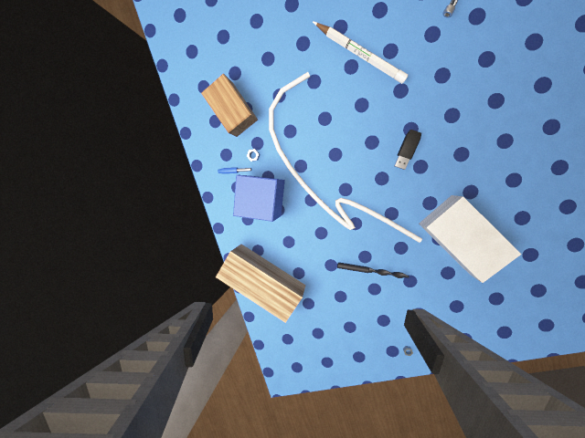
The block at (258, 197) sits 0.265 metres from the camera.
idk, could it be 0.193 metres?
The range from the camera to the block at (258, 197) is 0.265 metres.
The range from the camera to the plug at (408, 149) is 0.27 metres.
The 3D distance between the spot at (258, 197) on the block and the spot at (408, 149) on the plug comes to 0.17 metres.
